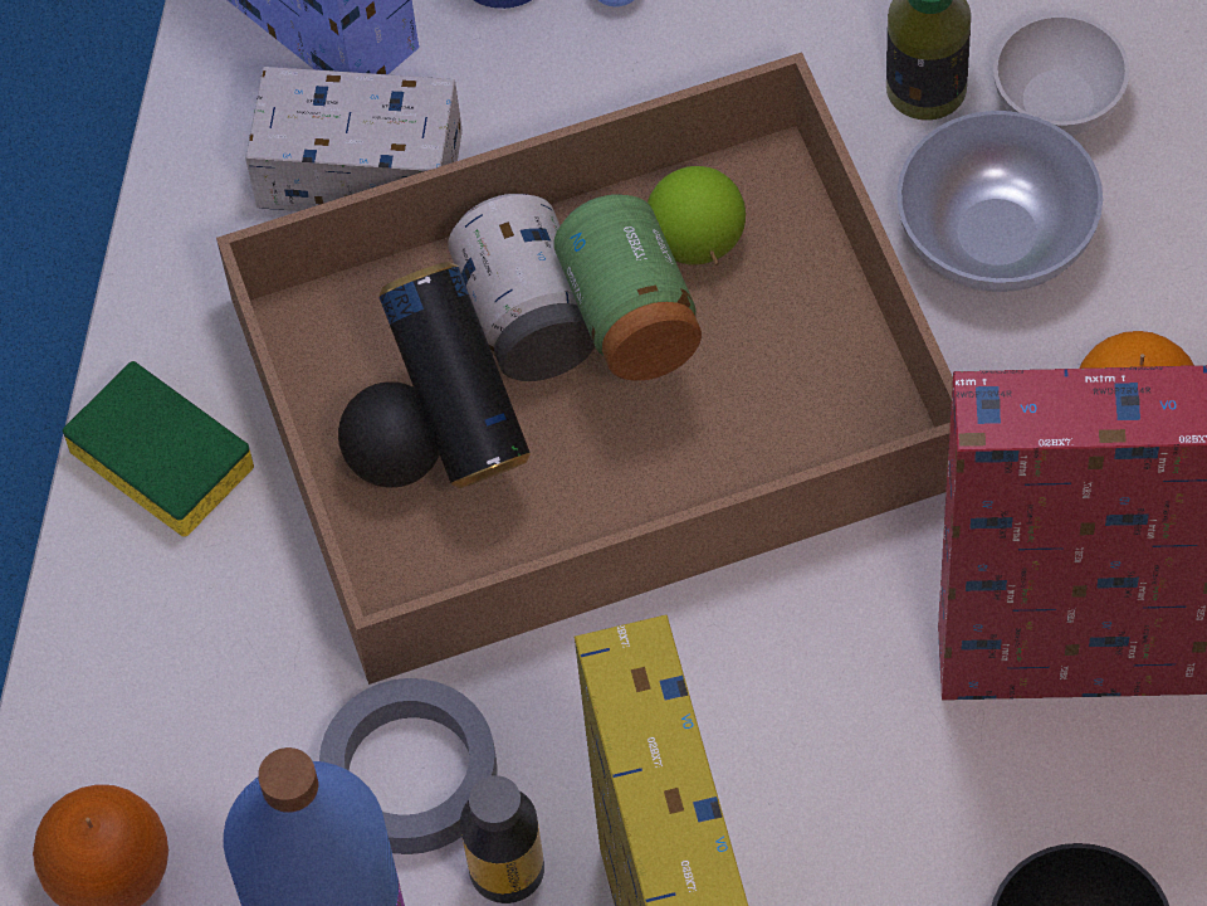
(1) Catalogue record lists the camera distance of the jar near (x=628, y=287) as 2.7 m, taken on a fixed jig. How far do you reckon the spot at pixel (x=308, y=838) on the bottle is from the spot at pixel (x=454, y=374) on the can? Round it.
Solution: approx. 0.5 m
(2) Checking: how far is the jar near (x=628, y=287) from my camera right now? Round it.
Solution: 2.7 m
